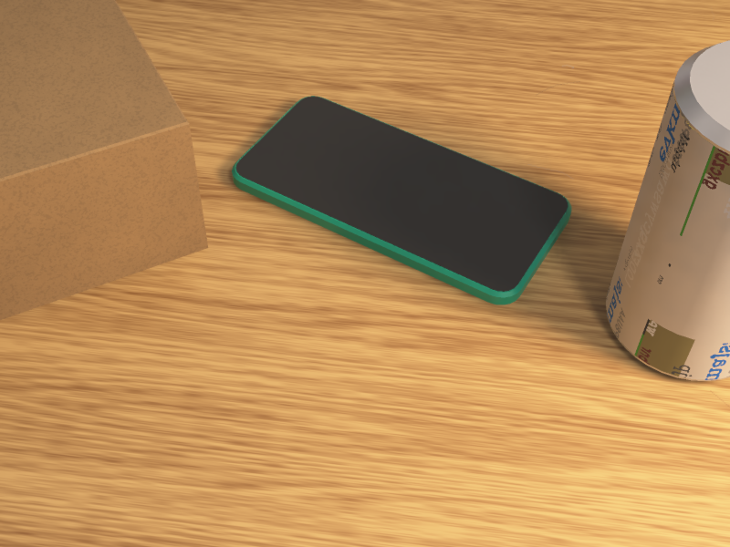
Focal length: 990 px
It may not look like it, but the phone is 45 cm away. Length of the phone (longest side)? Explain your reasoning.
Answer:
Depth: about 45.0 cm (your figure)
Edge pixels: (267, 131), (545, 257)
Size in the image = sqrt((545 - 267)^2 + (257 - 131)^2) = 305 px
True size = depth * size in the image / focal length = 45.0 * 305 / 990 = 13.9 cm
